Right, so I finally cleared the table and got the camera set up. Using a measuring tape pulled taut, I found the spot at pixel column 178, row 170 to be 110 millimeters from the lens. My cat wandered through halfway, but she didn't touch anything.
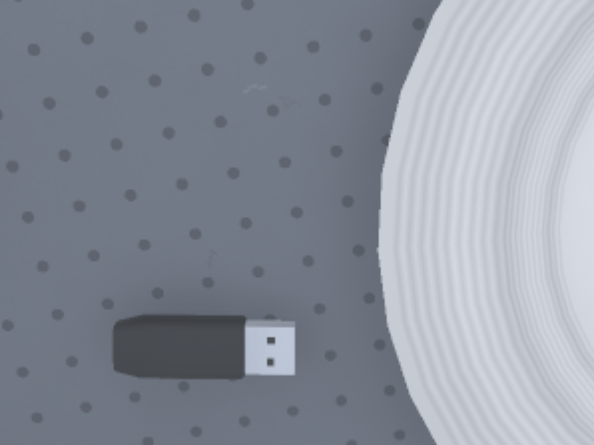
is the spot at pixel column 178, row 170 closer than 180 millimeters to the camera Yes
